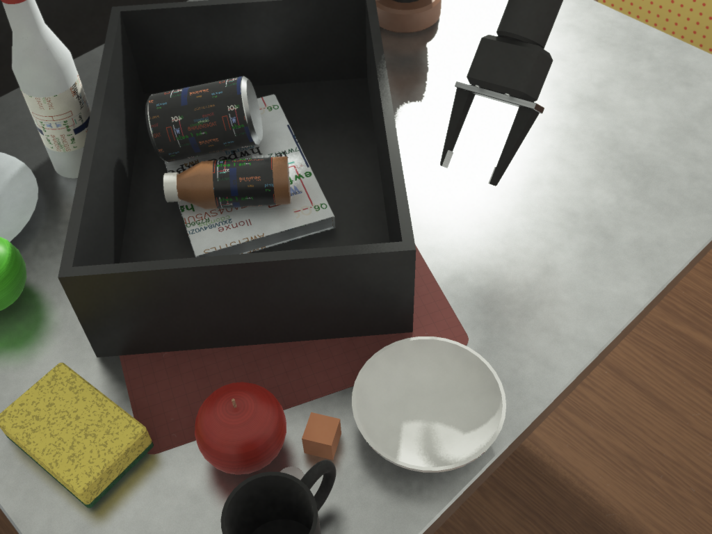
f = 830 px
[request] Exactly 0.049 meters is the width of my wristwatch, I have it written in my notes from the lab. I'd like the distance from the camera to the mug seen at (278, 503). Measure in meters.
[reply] 0.647
